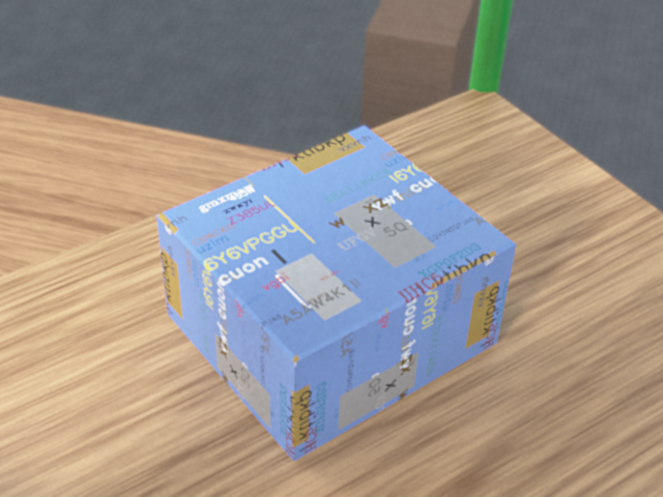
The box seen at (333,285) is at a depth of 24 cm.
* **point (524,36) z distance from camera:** 261 cm
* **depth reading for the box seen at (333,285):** 24 cm
